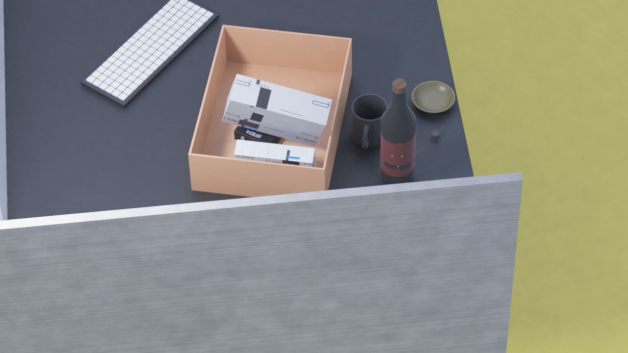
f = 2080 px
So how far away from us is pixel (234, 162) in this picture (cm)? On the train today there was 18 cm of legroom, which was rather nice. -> 453 cm
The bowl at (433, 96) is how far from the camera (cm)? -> 479 cm
